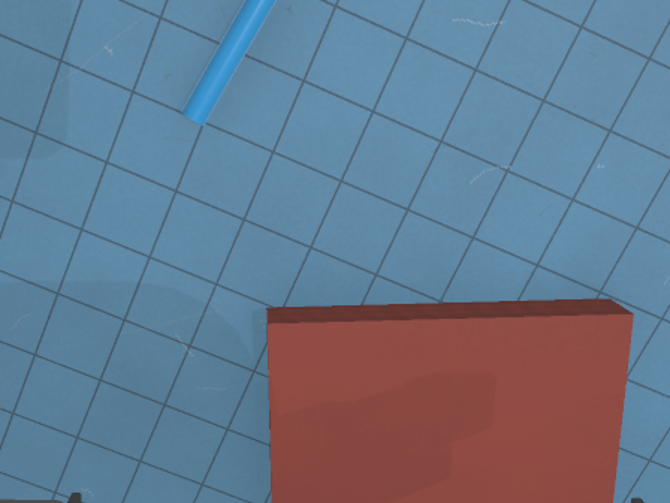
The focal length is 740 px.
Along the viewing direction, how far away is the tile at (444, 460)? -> 148 millimetres.
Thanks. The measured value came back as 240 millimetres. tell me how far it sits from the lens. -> 240 millimetres.
